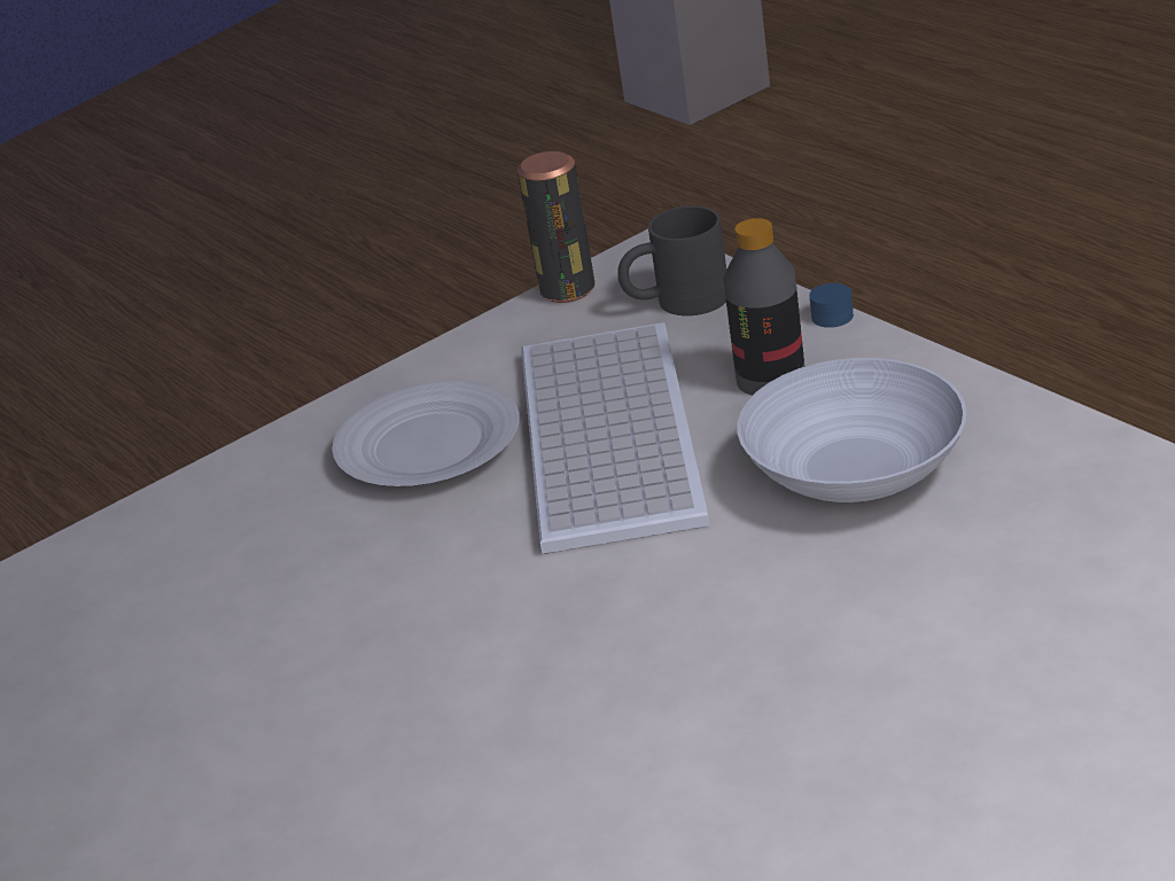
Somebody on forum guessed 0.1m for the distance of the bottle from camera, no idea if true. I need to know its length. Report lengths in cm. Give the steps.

Depth ≈ 160.7 cm
Edge pixels: (752, 219), (771, 380)
Size in pixels = √((771 − 752)² + (380 − 219)²) = 162 px
Focal length ≈ 1960 px
Physical size = depth × size in pixels ÷ focal length = 160.7 × 162 ÷ 1960 = 13.3 cm
